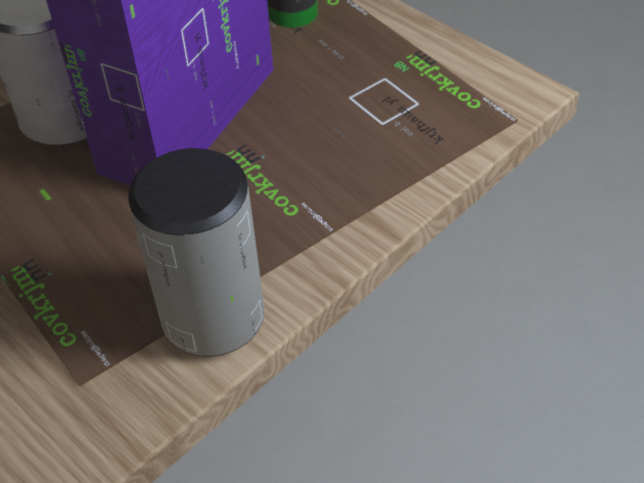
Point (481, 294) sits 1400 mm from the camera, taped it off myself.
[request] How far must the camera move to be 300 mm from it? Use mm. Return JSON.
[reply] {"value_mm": 1100}
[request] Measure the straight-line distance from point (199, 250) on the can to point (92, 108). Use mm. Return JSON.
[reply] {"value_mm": 179}
